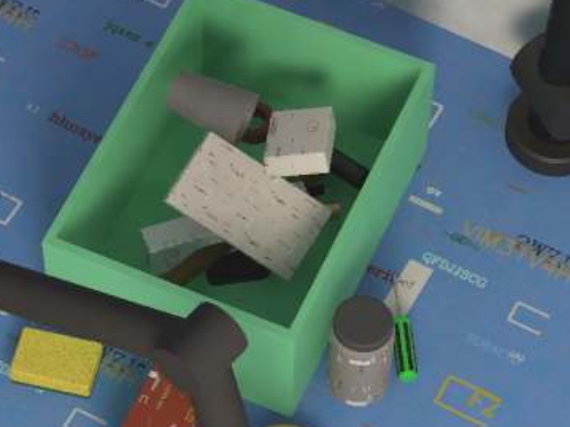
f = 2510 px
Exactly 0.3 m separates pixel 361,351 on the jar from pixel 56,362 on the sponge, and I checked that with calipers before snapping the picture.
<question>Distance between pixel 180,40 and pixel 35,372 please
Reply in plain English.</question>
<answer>It comes to 0.36 m.</answer>
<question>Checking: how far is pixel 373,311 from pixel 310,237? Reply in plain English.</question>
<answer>It comes to 0.13 m.</answer>
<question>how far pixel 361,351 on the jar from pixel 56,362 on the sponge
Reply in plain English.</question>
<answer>0.3 m</answer>
